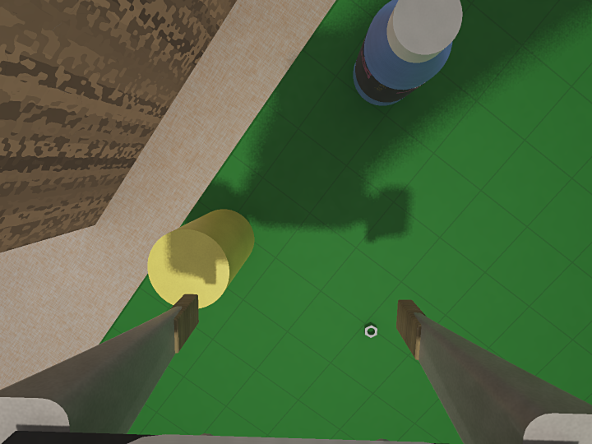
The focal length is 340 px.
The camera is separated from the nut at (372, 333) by 27.7 centimeters.
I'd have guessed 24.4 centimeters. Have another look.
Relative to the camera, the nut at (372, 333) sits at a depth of 27.7 centimeters.
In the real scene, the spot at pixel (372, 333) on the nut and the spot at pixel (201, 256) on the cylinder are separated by 16 centimeters, point to point.
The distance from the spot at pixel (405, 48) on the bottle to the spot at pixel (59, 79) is 57.4 centimeters.
